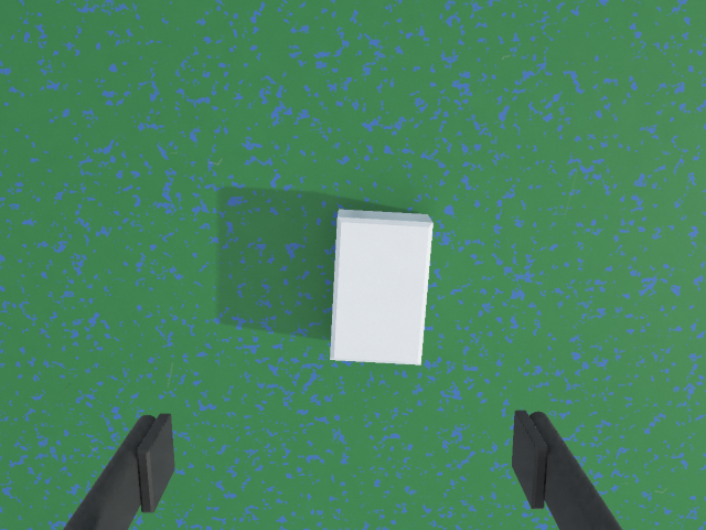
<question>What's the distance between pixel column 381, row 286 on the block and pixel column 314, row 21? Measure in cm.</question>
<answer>8.9 centimeters</answer>
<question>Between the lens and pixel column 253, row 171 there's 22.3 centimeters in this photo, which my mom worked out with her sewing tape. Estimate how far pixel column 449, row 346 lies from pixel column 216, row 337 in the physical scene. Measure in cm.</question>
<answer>8.5 centimeters</answer>
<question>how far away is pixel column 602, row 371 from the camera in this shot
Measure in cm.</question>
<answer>23.9 centimeters</answer>
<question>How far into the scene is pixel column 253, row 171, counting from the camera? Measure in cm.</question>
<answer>22.3 centimeters</answer>
